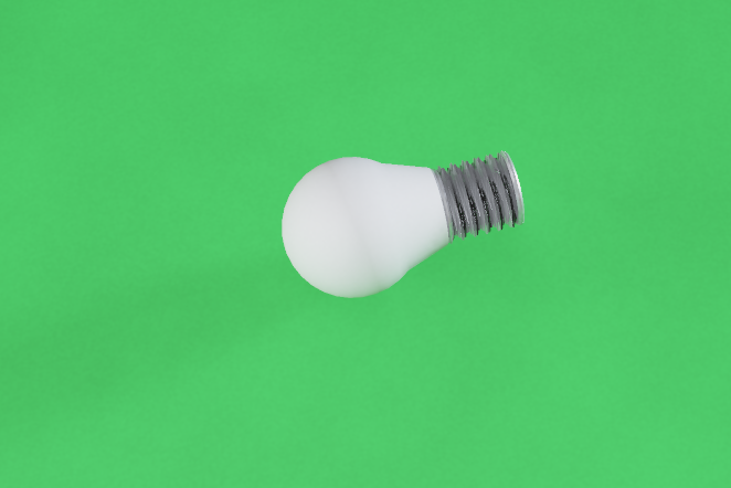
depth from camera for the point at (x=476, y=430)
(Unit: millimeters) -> 341
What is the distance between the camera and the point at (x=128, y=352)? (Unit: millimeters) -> 350
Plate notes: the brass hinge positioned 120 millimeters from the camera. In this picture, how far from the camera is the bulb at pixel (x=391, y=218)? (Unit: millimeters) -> 338
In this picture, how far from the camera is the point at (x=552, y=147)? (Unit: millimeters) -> 365
